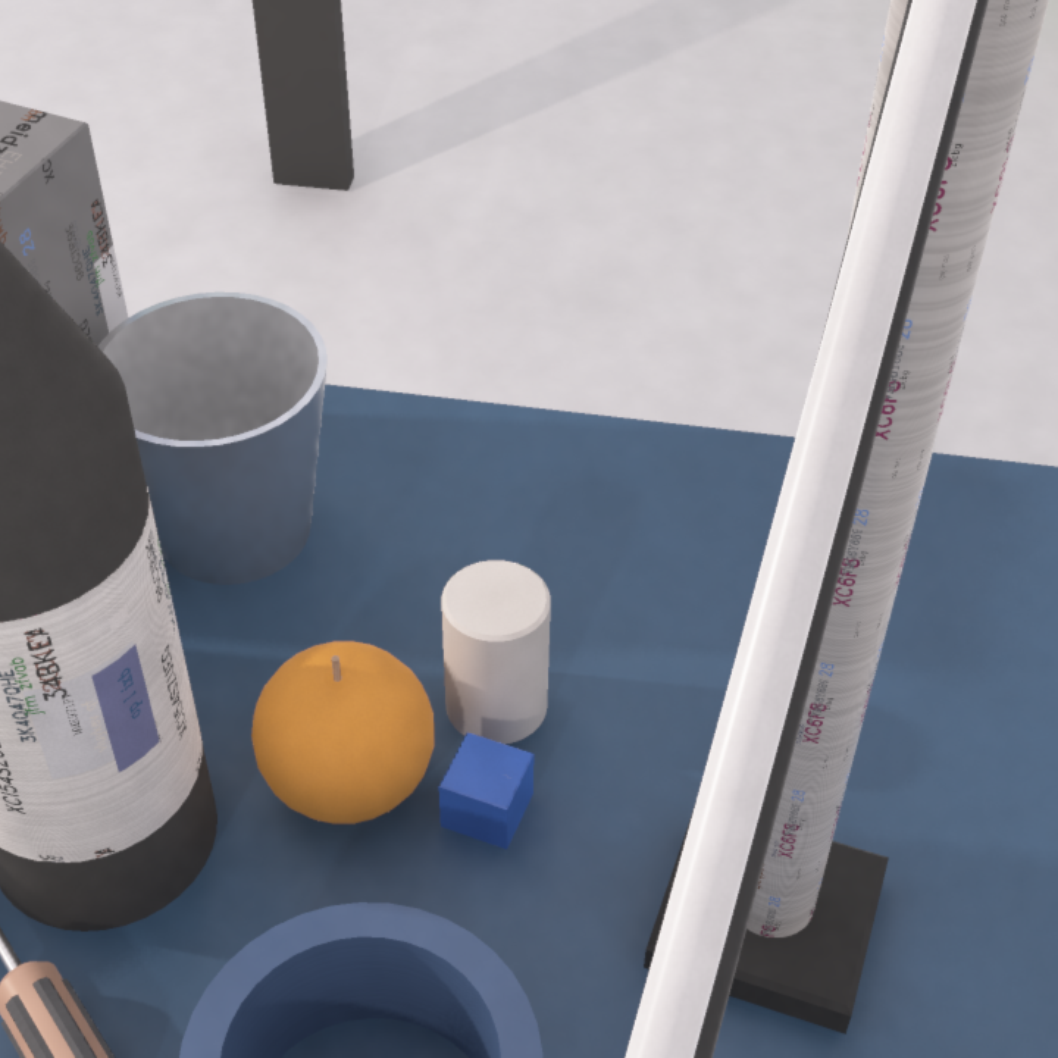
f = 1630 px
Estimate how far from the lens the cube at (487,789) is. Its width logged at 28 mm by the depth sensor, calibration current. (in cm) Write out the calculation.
Real span ≈ 2.8 cm, as given
Endpoints: (446, 776), (526, 804)
Span in pixels = sqrt((526 - 446)^2 + (804 - 776)^2) = 85 px
Distance from the camera = focal length * real span / span in pixels = 1630 * 2.8 / 85 = 53.7 cm
